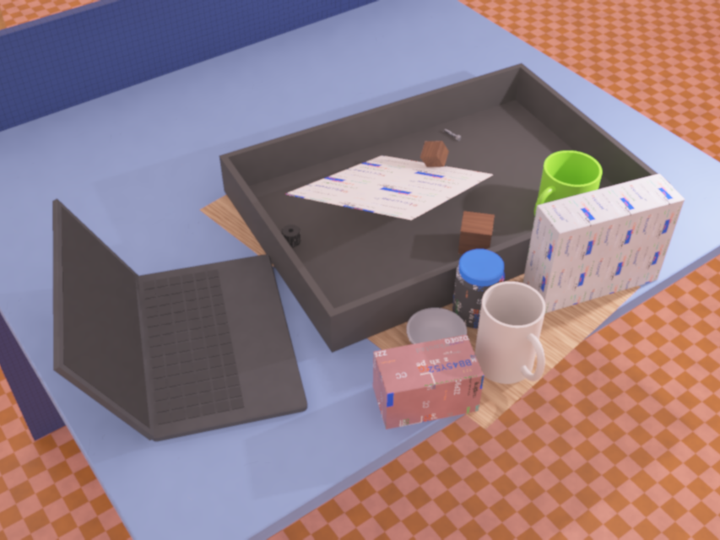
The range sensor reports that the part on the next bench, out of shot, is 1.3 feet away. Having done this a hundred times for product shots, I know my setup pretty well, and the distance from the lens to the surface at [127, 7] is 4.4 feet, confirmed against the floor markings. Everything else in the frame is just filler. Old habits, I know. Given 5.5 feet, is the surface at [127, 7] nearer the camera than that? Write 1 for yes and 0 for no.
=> 1
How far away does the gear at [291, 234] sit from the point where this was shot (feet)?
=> 3.7 feet.
